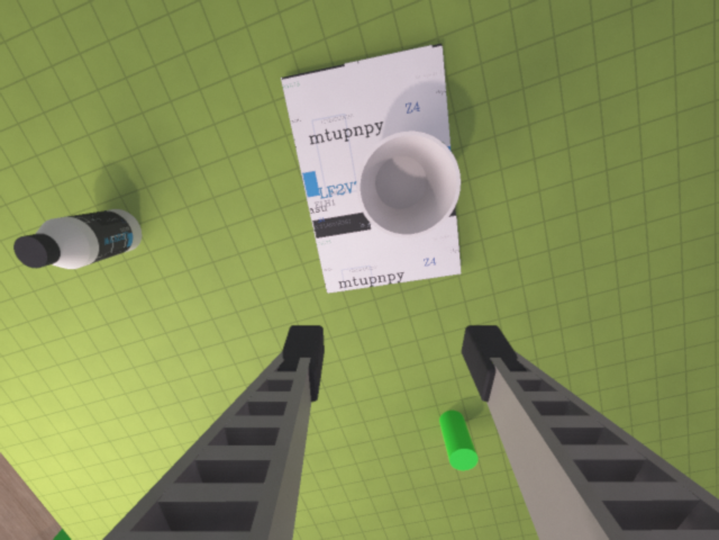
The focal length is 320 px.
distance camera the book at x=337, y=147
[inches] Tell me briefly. About 13.2 inches.
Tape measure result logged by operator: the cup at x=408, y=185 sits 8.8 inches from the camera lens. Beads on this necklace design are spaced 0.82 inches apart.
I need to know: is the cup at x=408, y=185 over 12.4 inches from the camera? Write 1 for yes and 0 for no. 0
